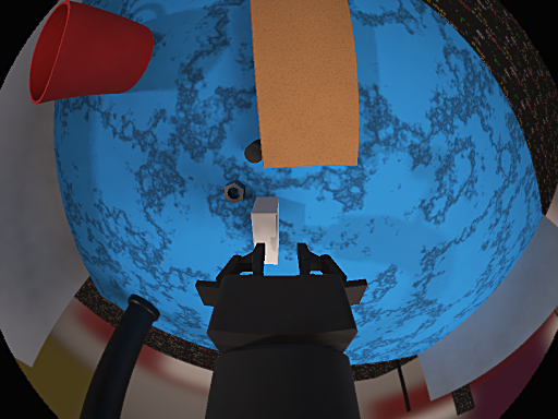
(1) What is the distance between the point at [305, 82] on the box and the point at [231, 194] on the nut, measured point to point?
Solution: 12.9 centimeters
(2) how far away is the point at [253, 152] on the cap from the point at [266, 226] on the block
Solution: 6.5 centimeters
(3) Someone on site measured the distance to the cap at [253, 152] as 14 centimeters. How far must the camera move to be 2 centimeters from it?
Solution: 12 centimeters
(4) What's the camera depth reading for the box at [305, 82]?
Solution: 9.5 centimeters
